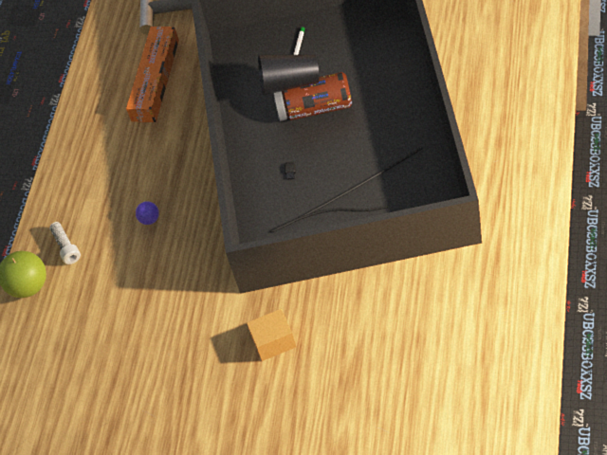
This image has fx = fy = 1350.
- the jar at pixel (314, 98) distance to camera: 8 ft
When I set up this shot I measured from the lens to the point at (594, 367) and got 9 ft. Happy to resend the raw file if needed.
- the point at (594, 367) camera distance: 9 ft
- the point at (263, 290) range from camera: 7 ft
